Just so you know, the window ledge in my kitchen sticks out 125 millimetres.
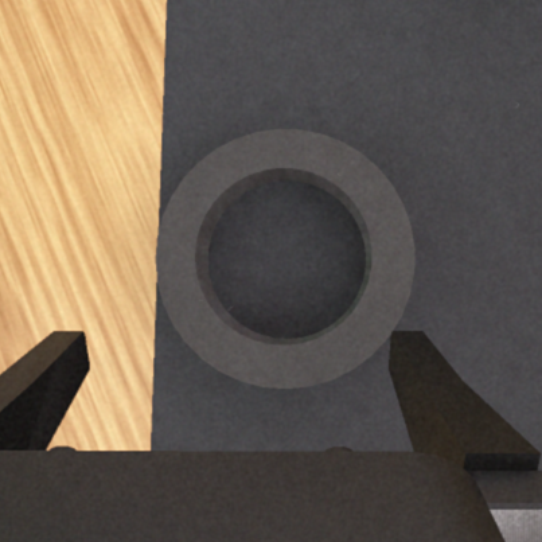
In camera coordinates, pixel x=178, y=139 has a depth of 228 millimetres.
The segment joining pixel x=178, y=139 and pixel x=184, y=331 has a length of 97 millimetres.
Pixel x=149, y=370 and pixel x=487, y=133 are 197 millimetres apart.
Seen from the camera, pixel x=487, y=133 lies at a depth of 213 millimetres.
